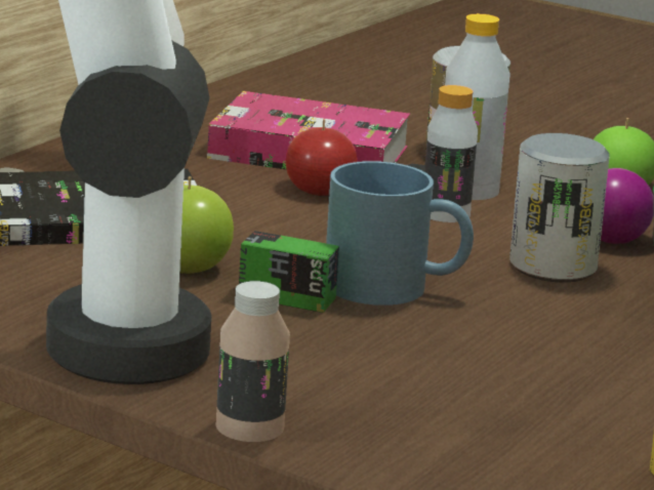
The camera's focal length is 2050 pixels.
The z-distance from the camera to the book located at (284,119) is 2 metres.
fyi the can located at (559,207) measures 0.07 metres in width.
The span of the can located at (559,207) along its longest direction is 0.12 metres.
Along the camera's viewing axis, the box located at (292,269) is 1.56 metres out.
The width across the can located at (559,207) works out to 0.07 metres.
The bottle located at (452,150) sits 1.74 metres from the camera.
